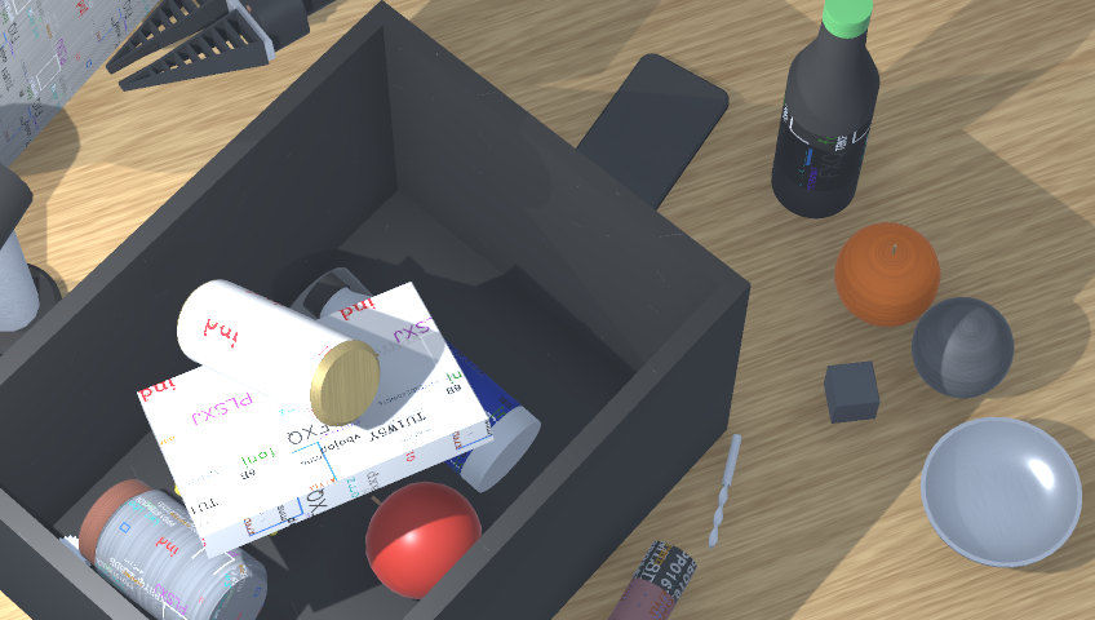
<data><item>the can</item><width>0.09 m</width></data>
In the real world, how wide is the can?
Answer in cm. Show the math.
Actual span: about 9.0 cm, as given
There's nothing to calculate: the width is 9.0 cm.
